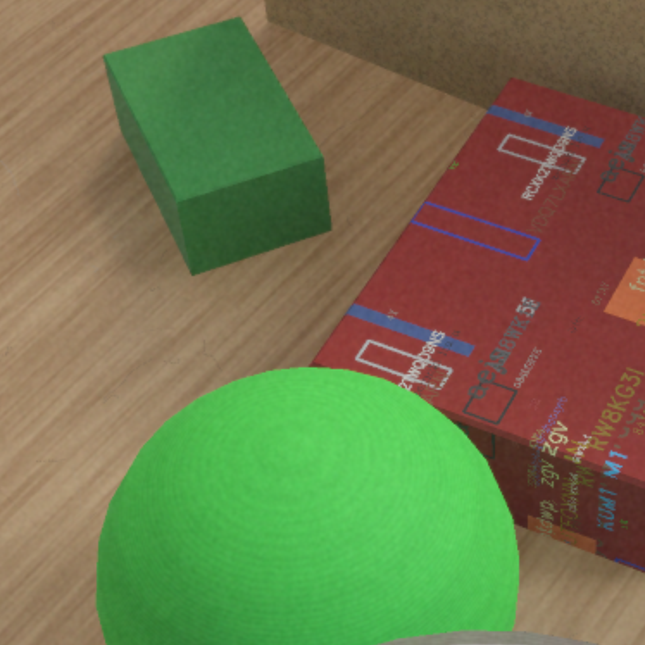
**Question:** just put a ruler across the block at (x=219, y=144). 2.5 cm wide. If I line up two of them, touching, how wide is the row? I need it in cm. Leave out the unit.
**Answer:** 5

